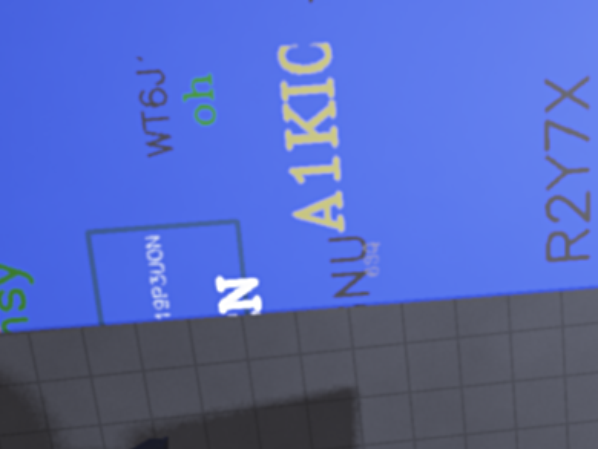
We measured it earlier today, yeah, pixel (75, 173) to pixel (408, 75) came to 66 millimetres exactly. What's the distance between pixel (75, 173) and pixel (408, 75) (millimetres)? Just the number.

66

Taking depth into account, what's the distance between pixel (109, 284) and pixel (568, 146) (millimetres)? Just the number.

93

